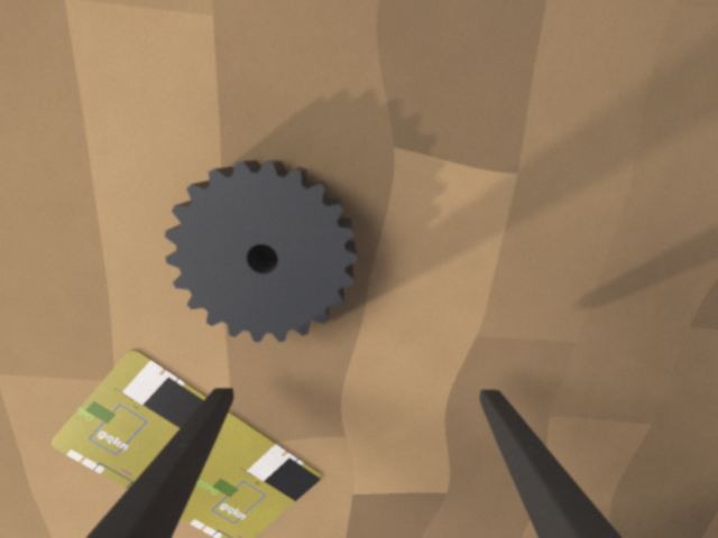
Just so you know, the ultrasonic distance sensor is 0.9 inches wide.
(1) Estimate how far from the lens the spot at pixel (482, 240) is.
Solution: 4.4 inches
